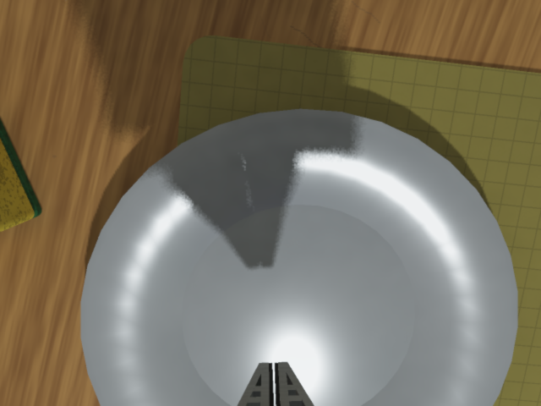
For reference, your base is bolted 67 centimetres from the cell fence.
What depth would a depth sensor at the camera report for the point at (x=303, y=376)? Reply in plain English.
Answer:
It's about 21.9 centimetres away.
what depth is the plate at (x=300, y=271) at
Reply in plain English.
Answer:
Its depth is about 21 centimetres.
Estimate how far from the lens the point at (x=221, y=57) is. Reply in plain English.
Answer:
Around 19.6 centimetres.
